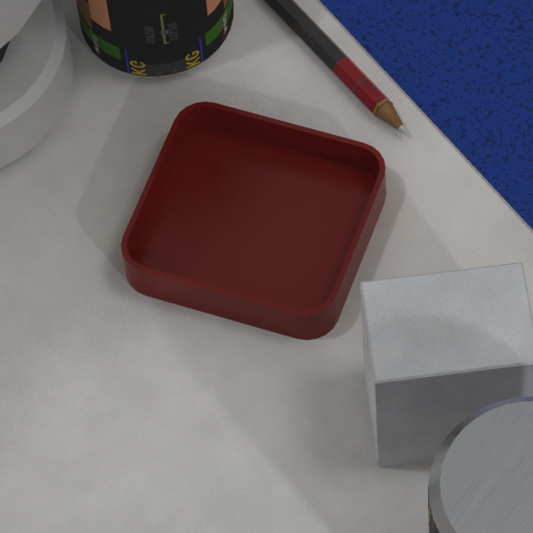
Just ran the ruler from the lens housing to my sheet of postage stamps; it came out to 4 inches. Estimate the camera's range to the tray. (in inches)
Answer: 48.2 inches or so.
